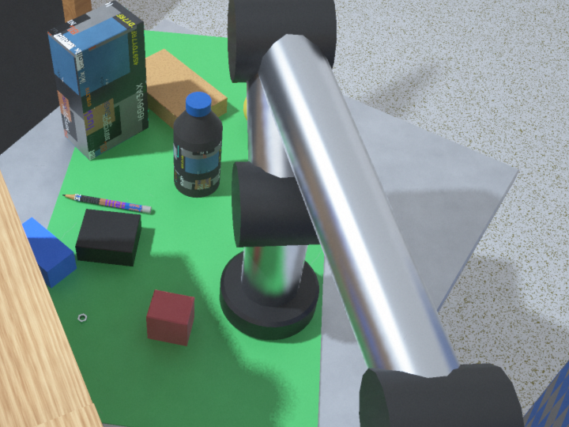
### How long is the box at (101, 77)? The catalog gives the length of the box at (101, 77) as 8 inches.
8 inches.

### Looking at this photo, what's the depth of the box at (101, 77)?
40.1 inches.

